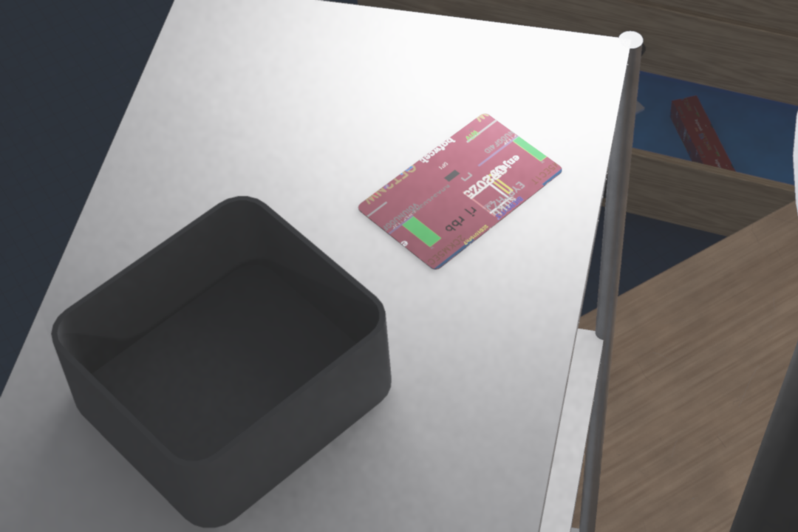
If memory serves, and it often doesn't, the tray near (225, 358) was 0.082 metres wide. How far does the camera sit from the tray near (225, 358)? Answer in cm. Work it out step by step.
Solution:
True size ~ 11.9 cm
Edges: (112, 445), (337, 263)
Size in pixels = sqrt((337 - 112)**2 + (445 - 263)**2) = 289 px
Focal length ~ 1640 px
Depth = focal length * true size / size in pixels = 1640 * 11.9 / 289 = 67.5 cm
